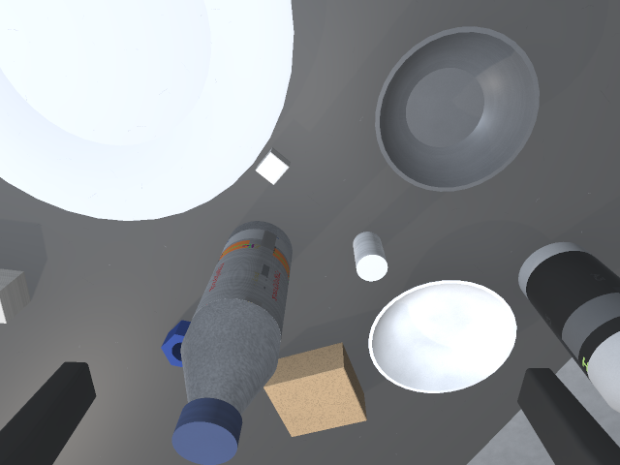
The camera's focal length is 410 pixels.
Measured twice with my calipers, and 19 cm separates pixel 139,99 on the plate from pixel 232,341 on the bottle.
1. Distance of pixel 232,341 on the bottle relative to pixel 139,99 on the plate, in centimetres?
19 cm
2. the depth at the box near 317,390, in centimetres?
37.6 cm
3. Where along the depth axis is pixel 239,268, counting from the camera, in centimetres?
26.9 cm
